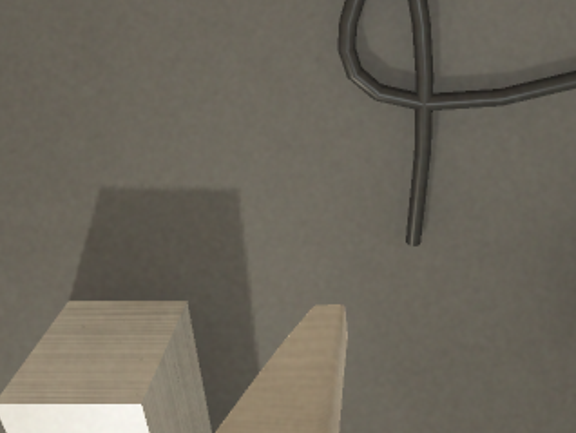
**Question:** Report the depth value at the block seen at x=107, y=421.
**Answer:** I'd estimate 22.9 cm.

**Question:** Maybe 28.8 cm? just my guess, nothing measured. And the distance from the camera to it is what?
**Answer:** 22.9 cm, roughly.

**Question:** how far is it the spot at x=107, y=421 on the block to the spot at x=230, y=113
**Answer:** Estimated: 12.5 cm.

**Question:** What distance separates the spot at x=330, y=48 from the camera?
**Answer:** Roughly 18.2 cm.

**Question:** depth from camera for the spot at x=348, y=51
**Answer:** It's roughly 17.5 cm from the lens.

